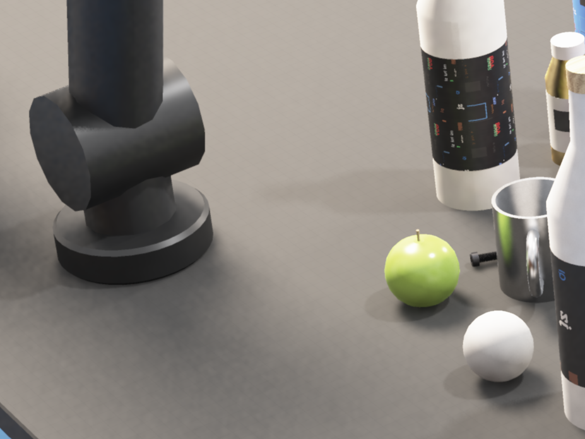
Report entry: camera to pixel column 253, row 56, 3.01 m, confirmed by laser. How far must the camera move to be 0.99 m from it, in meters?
2.02 m.
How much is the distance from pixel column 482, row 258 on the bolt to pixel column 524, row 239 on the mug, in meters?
0.09 m.
